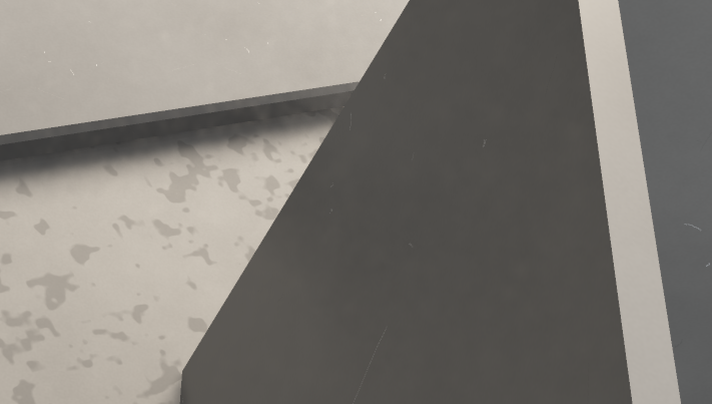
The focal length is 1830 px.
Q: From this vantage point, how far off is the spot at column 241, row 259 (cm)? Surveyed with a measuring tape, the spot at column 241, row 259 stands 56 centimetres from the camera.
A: 56
